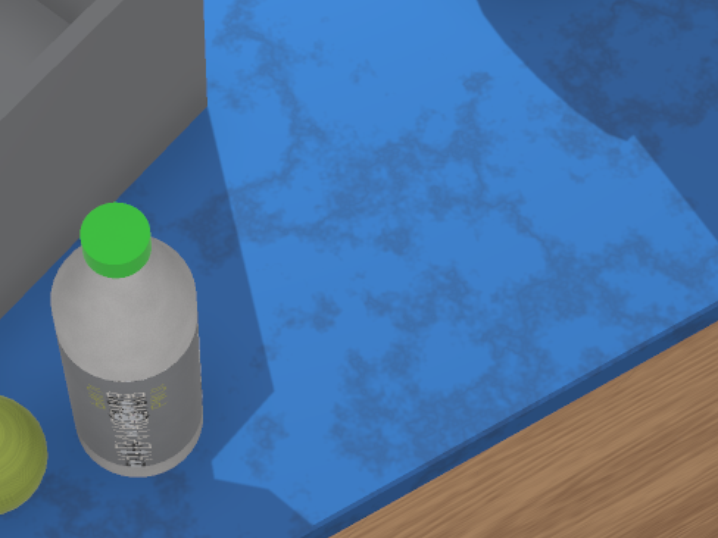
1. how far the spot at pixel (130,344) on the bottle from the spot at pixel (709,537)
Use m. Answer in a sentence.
They're about 1.063 metres apart.
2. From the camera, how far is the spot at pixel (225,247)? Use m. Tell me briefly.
Maybe 1.107 metres.
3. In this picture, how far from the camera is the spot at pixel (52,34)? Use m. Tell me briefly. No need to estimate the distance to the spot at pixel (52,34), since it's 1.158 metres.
Depth: 1.158 metres.
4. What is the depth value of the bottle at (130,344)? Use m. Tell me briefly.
0.911 metres.
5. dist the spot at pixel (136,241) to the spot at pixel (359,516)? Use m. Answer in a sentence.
I get 0.256 metres.
